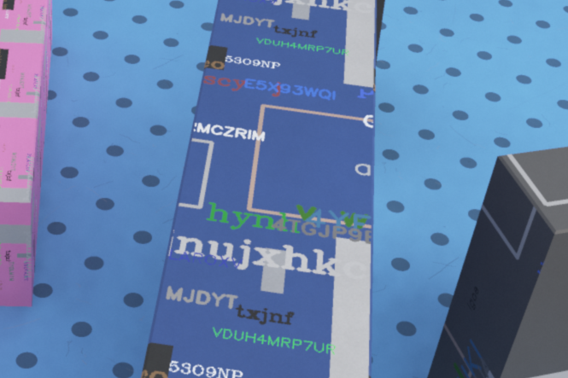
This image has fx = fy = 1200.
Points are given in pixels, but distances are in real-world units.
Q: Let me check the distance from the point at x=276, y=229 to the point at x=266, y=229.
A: As the crow flies, the point at x=276, y=229 to the point at x=266, y=229 is 0.003 m.
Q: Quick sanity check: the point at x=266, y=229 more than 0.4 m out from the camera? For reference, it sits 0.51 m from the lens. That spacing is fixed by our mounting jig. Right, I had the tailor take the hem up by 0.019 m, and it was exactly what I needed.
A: Yes.
